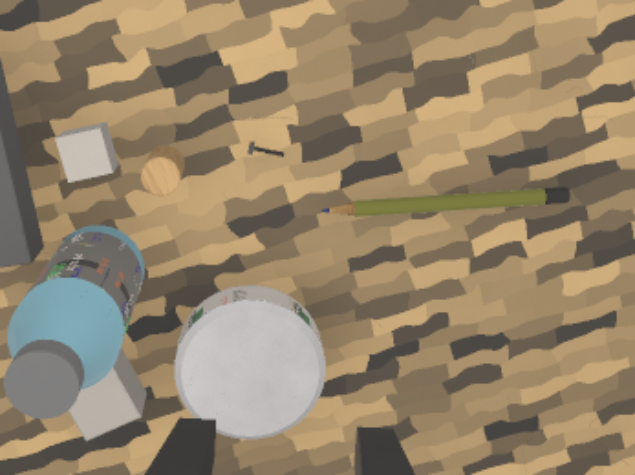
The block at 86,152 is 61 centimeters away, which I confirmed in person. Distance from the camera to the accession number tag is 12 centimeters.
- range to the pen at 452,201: 66 centimeters
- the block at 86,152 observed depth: 61 centimeters
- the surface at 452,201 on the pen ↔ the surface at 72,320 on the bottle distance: 29 centimeters
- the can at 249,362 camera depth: 64 centimeters
